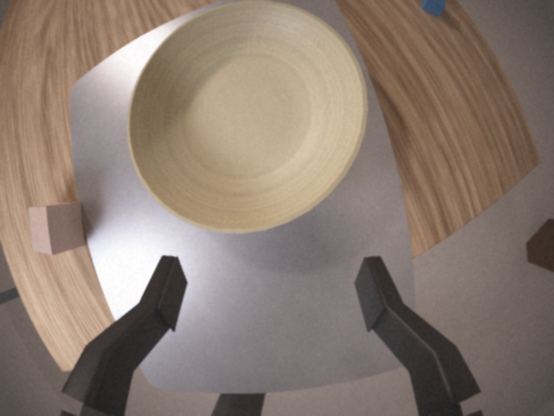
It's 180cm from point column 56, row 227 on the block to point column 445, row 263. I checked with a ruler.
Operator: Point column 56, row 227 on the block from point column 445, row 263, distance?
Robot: 180cm
